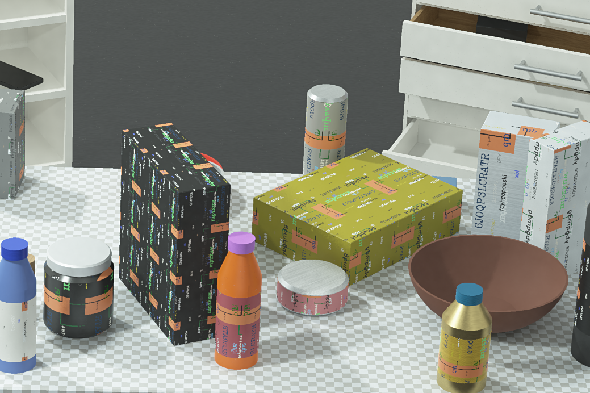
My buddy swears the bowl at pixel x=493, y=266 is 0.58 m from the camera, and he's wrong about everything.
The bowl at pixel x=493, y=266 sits 2.87 m from the camera.
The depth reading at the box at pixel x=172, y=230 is 2.65 m.
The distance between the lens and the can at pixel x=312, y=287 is 2.77 m.
